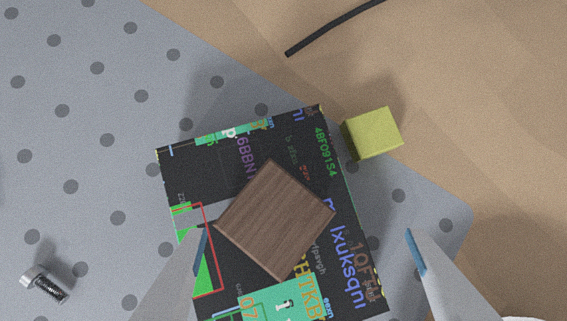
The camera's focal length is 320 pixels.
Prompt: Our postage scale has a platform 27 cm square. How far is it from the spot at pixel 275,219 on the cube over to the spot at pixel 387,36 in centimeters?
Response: around 20.4 cm

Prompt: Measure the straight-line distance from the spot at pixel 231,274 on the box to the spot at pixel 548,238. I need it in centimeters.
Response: around 24.8 cm

